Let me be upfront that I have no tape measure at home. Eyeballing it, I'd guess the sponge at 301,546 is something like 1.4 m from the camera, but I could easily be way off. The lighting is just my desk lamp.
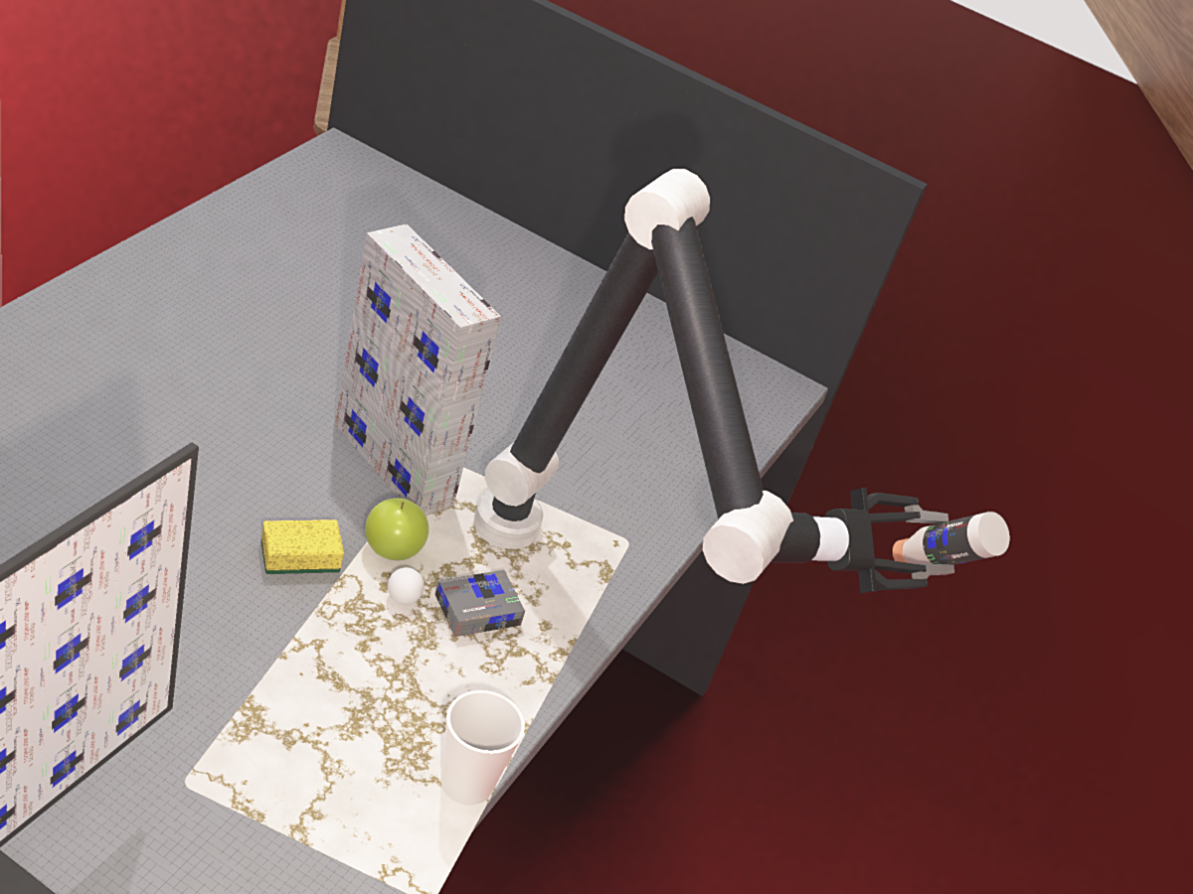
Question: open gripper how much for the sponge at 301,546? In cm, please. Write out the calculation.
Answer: Depth ≈ 184.9 cm
Edge pixels: (301, 521), (302, 573)
Apparent size = √((302 − 301)² + (573 − 521)²) = 52 px
Focal length ≈ 1560 px
Real size = depth × apparent size ÷ focal length = 184.9 × 52 ÷ 1560 = 6.2 cm
